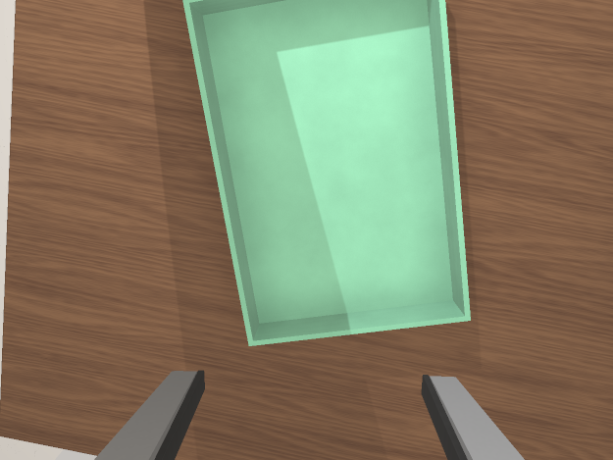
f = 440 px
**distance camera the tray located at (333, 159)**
40.3 centimeters

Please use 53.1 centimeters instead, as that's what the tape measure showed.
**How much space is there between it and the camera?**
53.1 centimeters

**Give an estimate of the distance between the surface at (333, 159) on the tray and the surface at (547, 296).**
32 centimeters

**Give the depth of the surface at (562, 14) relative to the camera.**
48.9 centimeters

